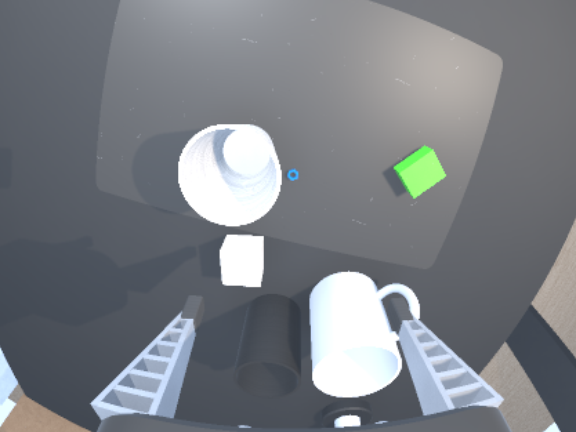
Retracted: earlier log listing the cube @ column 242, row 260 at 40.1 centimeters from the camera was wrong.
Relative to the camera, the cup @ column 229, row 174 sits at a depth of 29.2 centimeters.
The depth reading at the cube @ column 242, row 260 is 30.2 centimeters.
